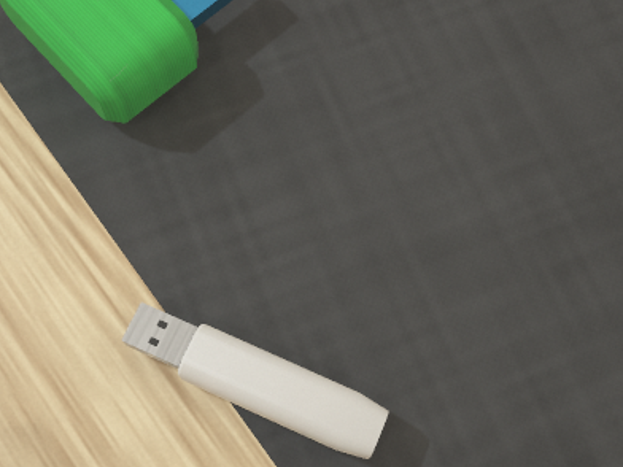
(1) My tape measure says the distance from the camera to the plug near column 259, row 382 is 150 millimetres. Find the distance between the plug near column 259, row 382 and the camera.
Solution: 150 millimetres
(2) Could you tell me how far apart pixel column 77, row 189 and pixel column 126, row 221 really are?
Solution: 12 millimetres
